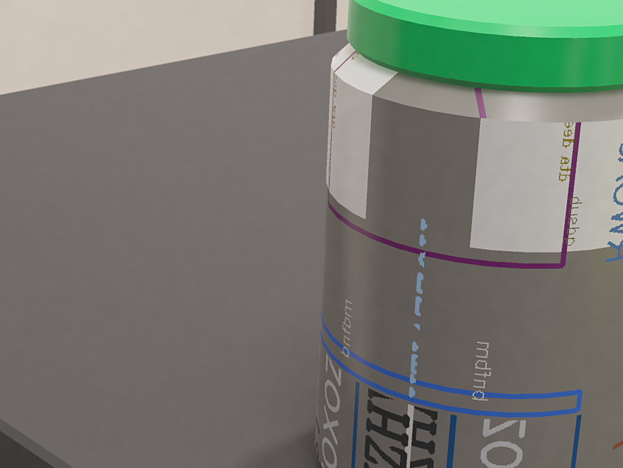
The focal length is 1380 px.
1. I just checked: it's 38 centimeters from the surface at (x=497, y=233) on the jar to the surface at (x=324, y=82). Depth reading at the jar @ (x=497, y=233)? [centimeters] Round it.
Approx. 26 centimeters
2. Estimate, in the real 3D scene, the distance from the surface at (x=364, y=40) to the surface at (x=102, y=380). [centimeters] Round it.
Approx. 13 centimeters
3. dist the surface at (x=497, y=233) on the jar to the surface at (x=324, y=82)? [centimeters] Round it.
38 centimeters
